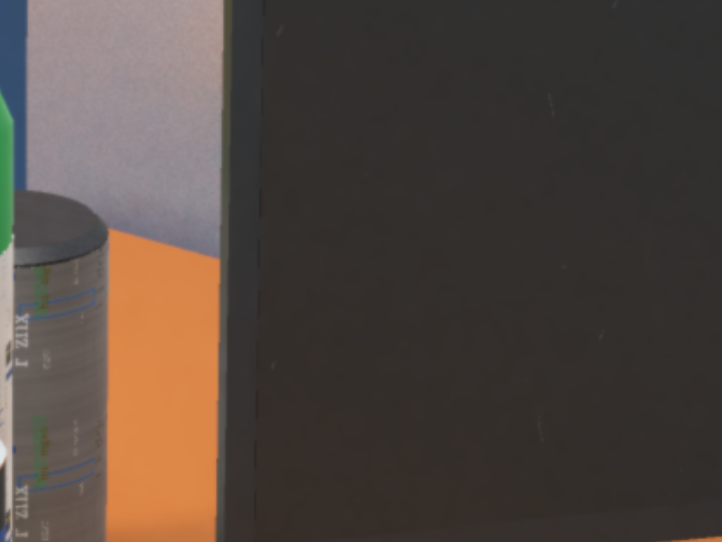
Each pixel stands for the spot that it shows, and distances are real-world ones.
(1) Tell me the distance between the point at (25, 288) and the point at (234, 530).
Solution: I get 19 centimeters.
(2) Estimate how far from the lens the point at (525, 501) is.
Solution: 173 centimeters or so.
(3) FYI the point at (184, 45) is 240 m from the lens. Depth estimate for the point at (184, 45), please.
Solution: About 236 centimeters, going by the photo. Is 240 m a typo?
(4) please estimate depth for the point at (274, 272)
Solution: Roughly 168 centimeters.
